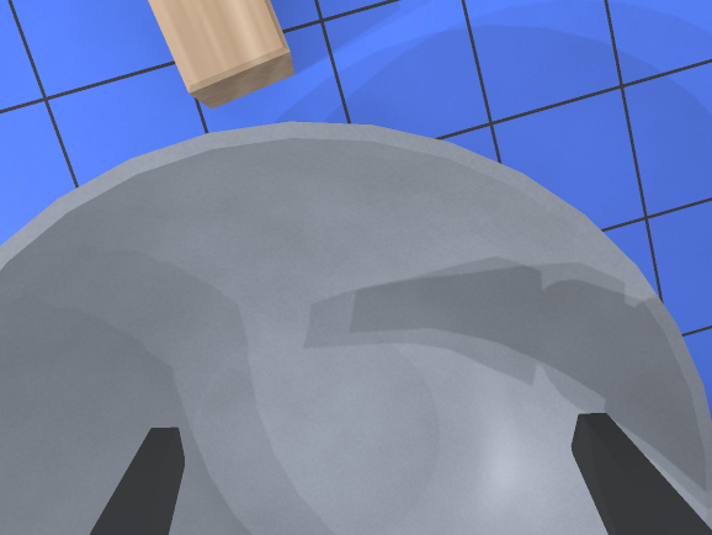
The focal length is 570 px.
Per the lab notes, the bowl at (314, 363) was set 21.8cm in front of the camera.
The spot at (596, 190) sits 22.1cm from the camera.
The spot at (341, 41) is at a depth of 20.6cm.
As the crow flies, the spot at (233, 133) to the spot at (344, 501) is 15.6cm.
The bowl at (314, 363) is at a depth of 21.8cm.
